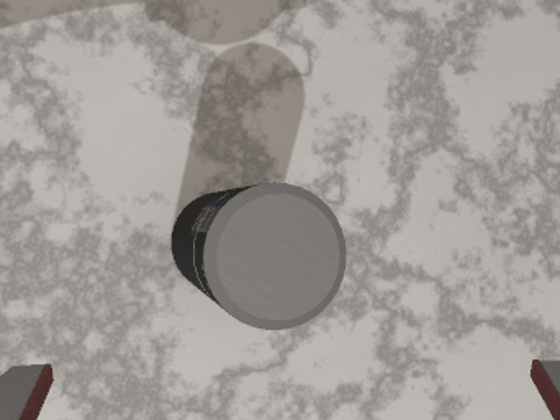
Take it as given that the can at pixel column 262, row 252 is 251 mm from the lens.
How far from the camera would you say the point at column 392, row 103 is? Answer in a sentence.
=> The point at column 392, row 103 sits 407 mm from the camera.
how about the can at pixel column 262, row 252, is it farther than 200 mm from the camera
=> yes
